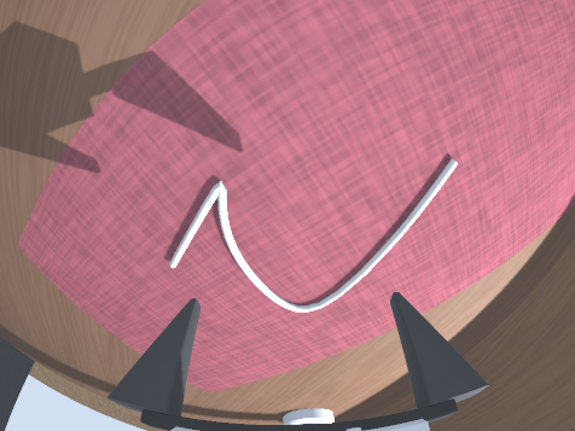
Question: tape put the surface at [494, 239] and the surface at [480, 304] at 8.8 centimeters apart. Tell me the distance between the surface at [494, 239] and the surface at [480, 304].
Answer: 8.8 centimeters

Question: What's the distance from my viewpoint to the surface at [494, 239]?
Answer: 17.1 centimeters

